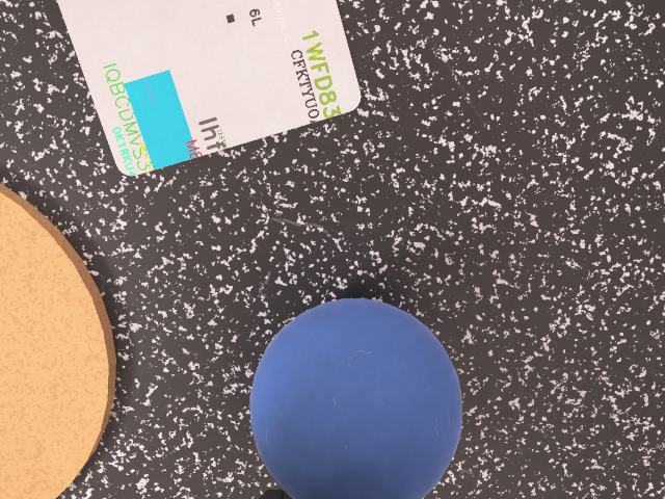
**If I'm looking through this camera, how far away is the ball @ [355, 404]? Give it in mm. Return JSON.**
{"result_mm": 76}

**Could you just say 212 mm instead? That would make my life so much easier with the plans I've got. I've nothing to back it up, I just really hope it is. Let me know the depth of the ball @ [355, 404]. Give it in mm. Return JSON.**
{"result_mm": 76}

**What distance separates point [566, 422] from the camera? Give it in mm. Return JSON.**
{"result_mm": 118}

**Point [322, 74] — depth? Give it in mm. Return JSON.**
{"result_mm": 103}

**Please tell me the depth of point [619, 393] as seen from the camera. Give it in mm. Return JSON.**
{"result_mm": 117}

